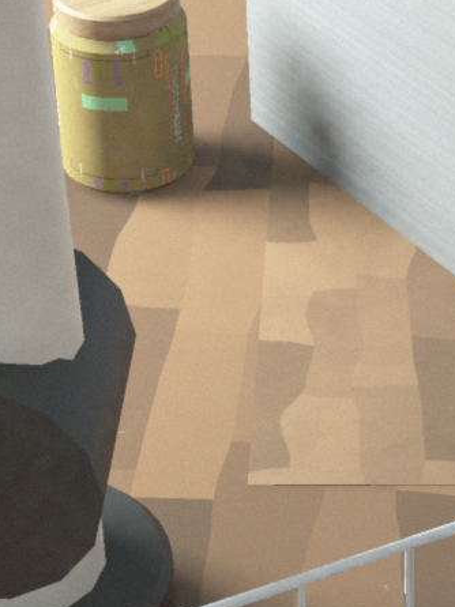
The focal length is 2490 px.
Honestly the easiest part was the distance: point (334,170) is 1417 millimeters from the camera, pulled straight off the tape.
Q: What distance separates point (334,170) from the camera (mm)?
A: 1417 millimeters.
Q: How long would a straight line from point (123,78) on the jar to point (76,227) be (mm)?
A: 88 millimeters.
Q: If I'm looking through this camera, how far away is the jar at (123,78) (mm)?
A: 1373 millimeters.
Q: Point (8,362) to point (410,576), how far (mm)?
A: 180 millimeters.
